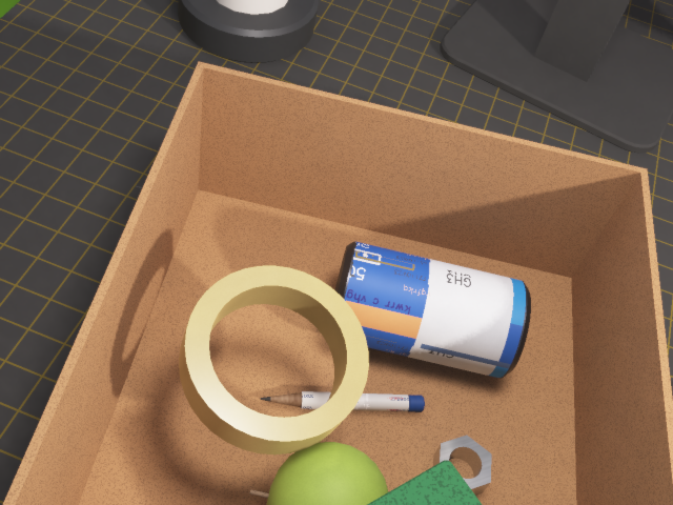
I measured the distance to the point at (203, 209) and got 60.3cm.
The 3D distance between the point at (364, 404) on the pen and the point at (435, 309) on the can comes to 7.5cm.
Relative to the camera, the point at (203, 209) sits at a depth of 60.3cm.
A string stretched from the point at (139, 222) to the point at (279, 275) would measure 8.2cm.
